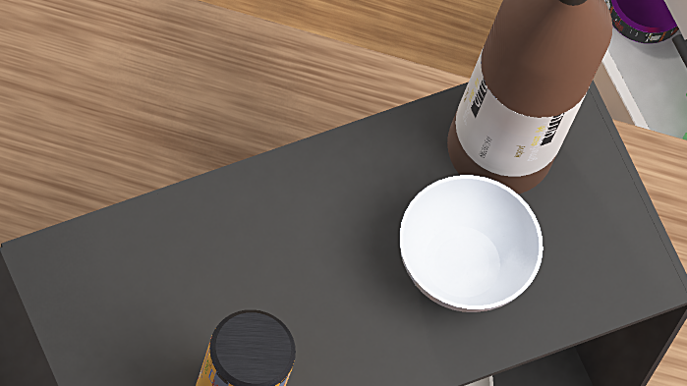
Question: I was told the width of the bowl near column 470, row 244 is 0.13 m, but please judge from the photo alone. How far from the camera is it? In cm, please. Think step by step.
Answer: Actual size ≈ 11.3 cm
Opposite edges: (400, 243), (542, 243)
Size in pixels = 542 − 400 = 142 px
Focal length ≈ 4230 px
Distance = focal length × actual size ÷ size in pixels = 4230 × 11.3 ÷ 142 = 336.6 cm
